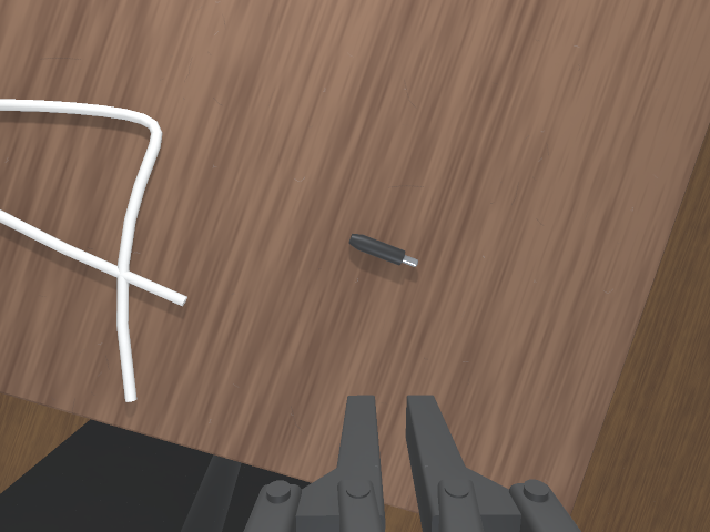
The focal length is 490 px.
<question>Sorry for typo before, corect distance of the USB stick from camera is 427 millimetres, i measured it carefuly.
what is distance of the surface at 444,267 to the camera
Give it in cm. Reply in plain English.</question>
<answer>That's 33.5 centimetres.</answer>
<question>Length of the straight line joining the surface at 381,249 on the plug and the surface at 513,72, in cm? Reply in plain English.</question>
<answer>roughly 15.3 centimetres</answer>
